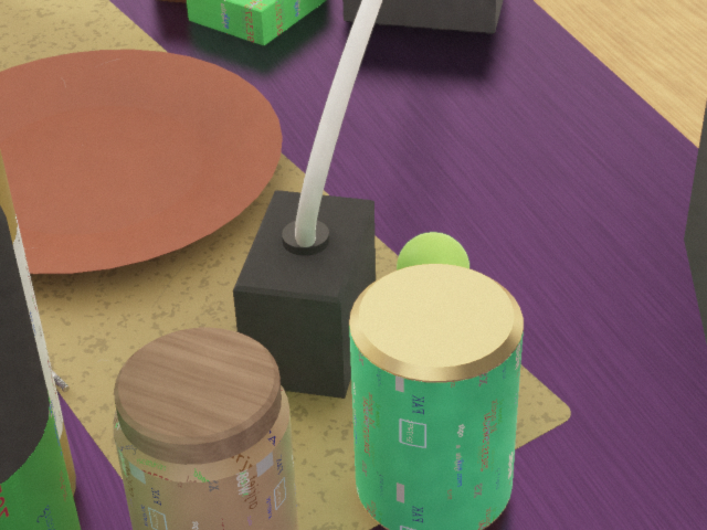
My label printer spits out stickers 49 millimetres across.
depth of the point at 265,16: 962 millimetres
